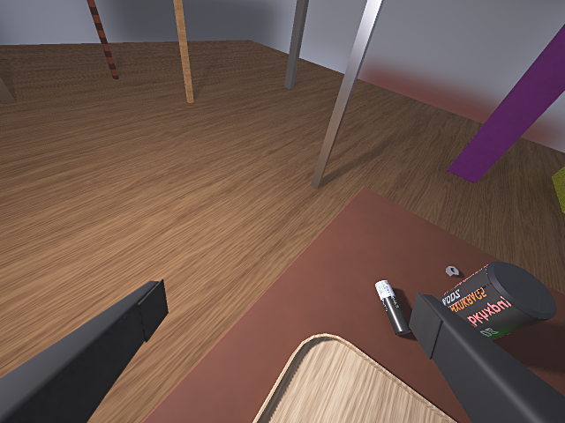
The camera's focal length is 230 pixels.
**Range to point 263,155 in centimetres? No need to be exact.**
180 cm

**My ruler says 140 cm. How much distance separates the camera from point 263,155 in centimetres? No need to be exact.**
140 cm

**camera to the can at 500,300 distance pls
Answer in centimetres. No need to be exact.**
18 cm

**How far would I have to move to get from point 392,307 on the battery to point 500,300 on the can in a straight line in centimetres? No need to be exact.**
9 cm

